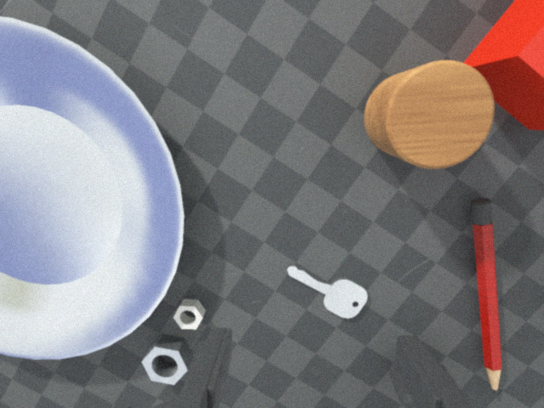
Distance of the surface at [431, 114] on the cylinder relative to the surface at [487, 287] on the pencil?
About 11.9 cm

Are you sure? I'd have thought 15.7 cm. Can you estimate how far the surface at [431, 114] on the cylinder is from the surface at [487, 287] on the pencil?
About 11.9 cm

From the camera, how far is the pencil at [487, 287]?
About 20.4 cm

